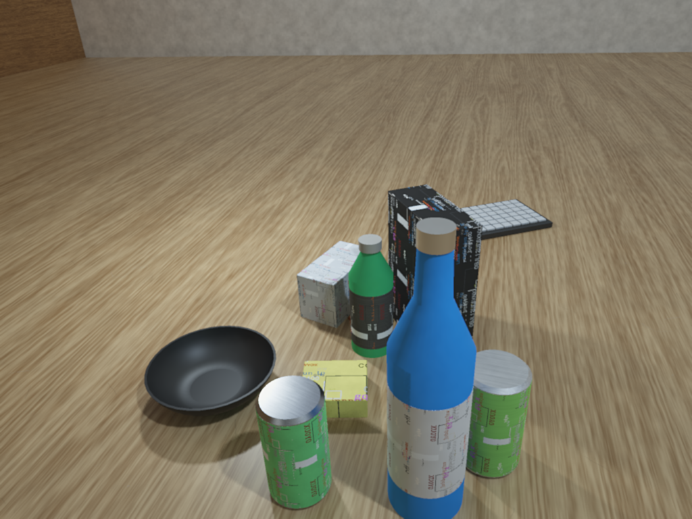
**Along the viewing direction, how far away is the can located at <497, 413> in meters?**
0.51m

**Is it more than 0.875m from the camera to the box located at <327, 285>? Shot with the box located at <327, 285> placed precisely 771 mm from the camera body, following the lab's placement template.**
no

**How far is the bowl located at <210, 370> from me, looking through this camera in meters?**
0.721m

